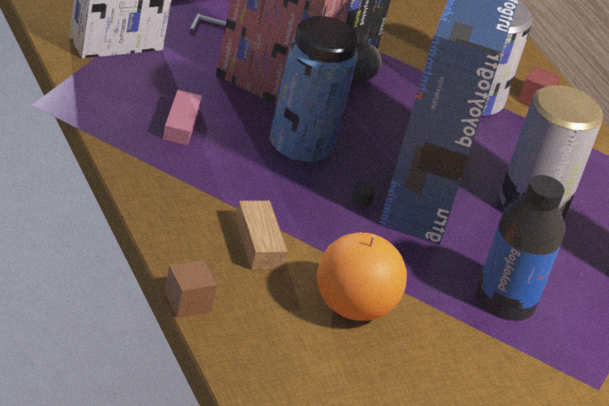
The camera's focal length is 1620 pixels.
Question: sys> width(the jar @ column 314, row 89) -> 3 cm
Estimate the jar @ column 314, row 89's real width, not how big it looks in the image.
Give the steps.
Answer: True span = 3.0 cm (as stated)
There's nothing to calculate: the width is 3.0 cm.
